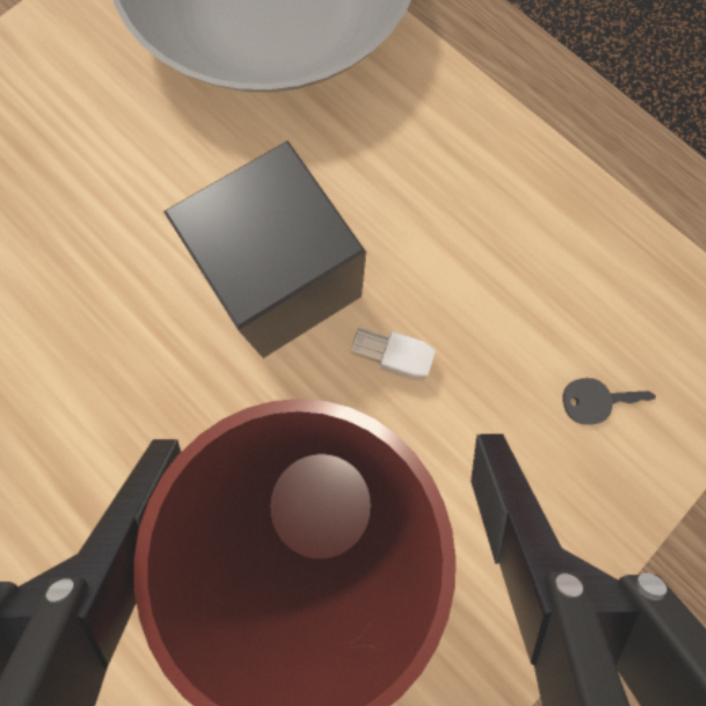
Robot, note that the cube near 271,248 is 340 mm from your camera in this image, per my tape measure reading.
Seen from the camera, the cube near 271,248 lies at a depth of 340 mm.
